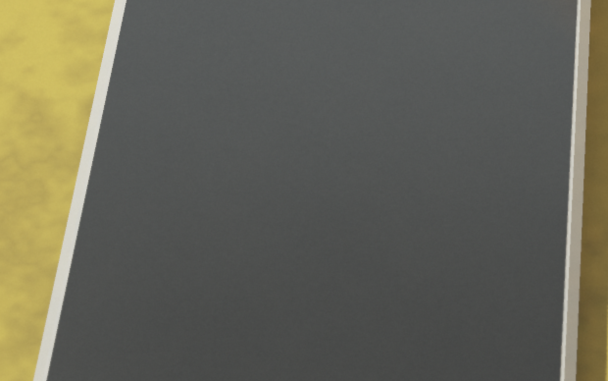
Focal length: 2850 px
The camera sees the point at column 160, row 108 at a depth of 39.6 cm.
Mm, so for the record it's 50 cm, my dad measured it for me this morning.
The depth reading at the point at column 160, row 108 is 50 cm.
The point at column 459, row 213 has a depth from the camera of 48.1 cm.
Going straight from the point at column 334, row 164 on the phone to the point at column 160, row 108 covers 3.4 cm.
